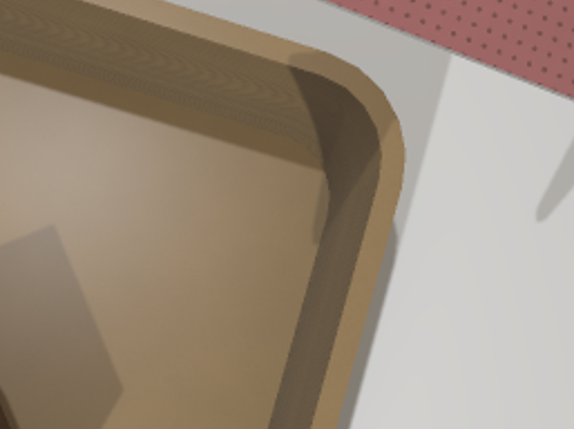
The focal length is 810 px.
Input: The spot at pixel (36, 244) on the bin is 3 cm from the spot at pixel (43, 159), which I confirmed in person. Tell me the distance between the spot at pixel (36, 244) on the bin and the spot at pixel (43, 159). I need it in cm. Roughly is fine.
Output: 3 cm
